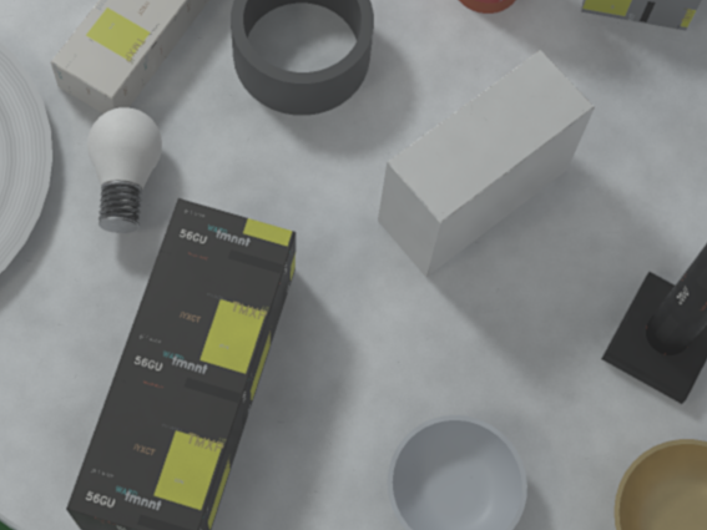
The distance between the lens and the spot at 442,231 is 35 inches.
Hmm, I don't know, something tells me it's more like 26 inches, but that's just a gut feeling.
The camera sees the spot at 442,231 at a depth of 35 inches.
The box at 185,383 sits 34 inches from the camera.
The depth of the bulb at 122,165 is 37 inches.
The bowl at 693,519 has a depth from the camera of 37 inches.
